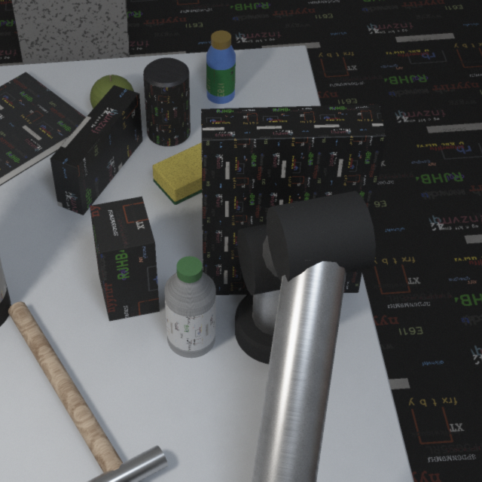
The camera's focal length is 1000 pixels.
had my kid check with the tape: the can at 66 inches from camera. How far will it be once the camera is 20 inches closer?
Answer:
46 inches.
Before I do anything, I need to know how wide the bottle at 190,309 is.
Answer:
2.7 inches.
